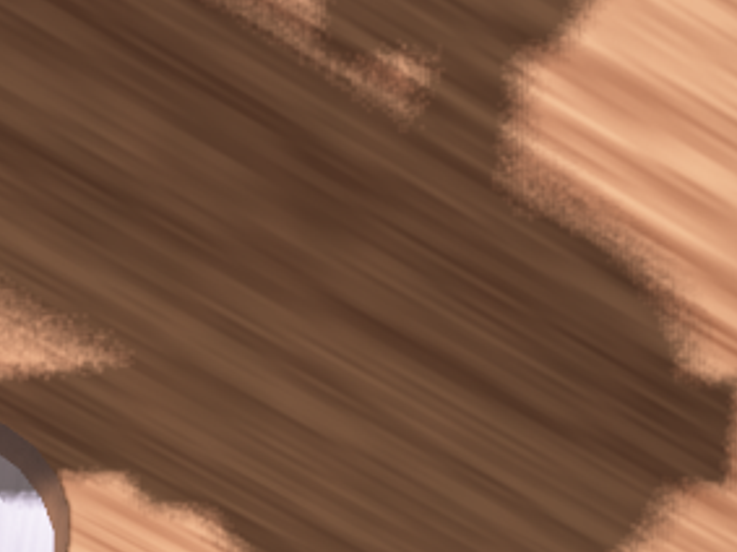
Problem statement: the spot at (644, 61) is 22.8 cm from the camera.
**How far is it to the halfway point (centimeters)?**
It works out to 11.4 cm.

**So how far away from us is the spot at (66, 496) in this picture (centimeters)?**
24.3 cm from the camera.

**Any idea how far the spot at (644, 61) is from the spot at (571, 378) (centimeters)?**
I get 7.6 cm.

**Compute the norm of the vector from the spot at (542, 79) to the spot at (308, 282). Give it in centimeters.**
I get 7.1 cm.

